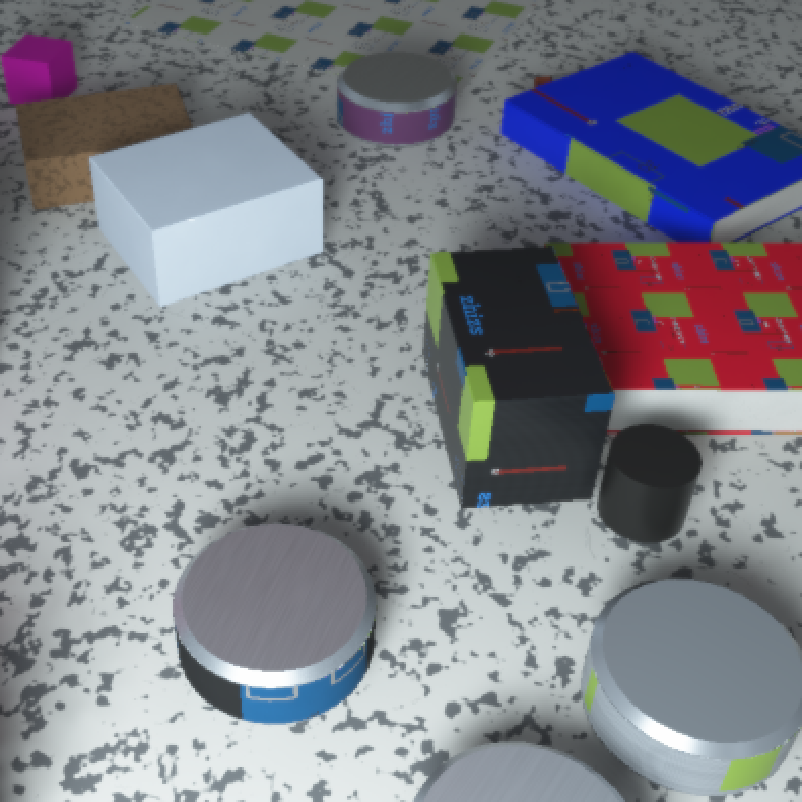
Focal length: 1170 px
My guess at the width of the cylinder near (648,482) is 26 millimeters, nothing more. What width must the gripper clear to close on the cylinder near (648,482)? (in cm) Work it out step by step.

Distance ≈ 53.8 cm
Endpoints: (605, 470), (690, 496)
Size in pixels = √((690 - 605)² + (496 - 470)²) = 89 px
True size = distance · size in pixels / focal length = 53.8 · 89 / 1170 = 4.1 cm
